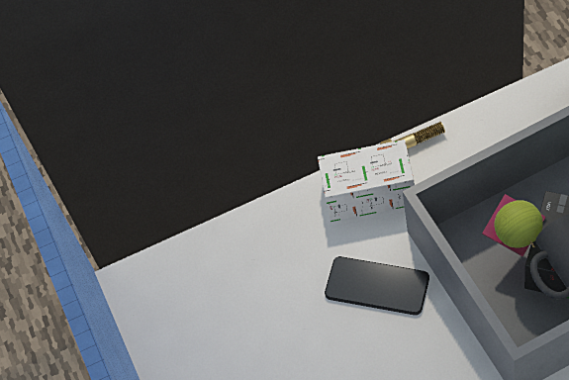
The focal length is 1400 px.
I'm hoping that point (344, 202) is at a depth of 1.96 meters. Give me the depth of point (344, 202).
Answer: around 2.05 meters
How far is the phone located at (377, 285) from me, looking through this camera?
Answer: around 2.02 meters
